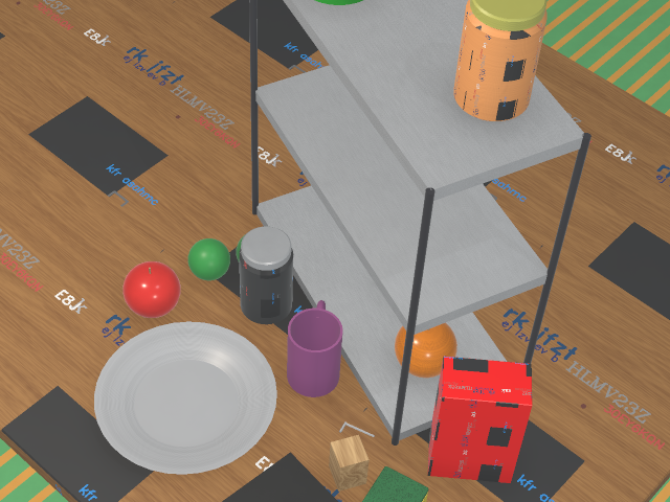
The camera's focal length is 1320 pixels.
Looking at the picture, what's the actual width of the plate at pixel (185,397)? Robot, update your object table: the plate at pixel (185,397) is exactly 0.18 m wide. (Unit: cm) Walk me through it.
True span = 18.0 cm, as given
So the width is 18.0 cm.
